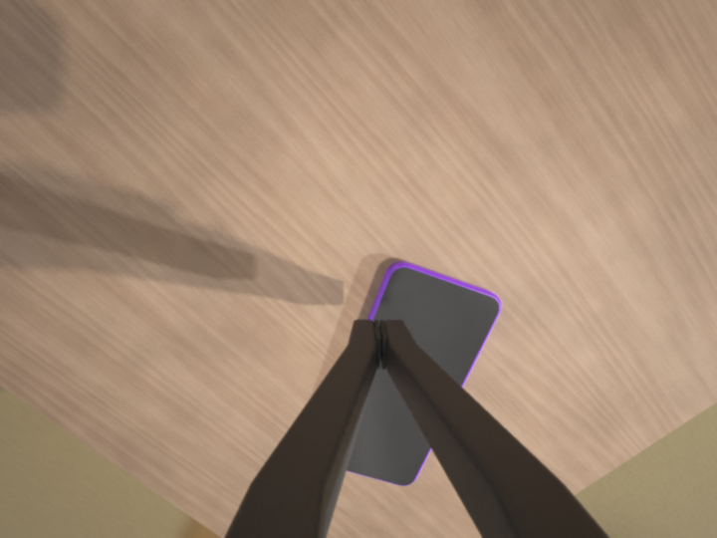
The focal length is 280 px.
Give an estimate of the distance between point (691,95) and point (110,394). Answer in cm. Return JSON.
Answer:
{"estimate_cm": 36.8}
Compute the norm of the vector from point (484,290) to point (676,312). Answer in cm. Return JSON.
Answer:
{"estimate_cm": 12.2}
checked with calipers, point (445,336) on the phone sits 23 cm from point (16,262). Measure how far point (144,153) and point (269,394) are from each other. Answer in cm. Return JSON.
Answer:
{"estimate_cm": 14.3}
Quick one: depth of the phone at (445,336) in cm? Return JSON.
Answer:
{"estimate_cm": 15.3}
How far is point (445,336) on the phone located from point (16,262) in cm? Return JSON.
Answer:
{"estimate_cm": 23}
